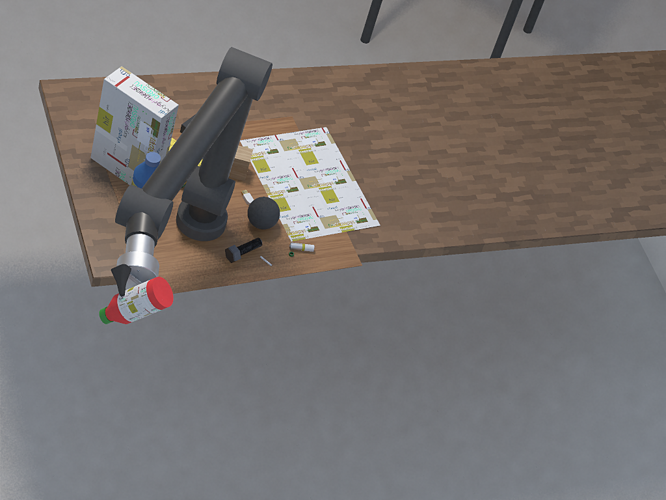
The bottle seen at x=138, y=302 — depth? 321 centimetres
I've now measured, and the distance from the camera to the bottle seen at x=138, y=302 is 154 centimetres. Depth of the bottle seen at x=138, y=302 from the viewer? 154 centimetres
